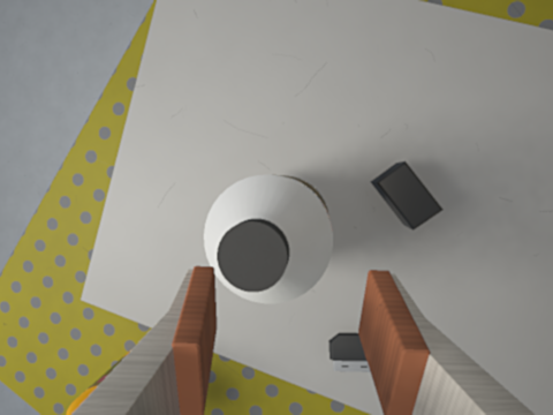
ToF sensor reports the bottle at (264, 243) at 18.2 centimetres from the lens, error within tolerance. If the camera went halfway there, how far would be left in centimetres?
9.1 centimeters
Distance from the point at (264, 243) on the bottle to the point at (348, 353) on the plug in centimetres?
21 centimeters
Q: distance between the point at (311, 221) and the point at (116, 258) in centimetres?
24.3 centimeters
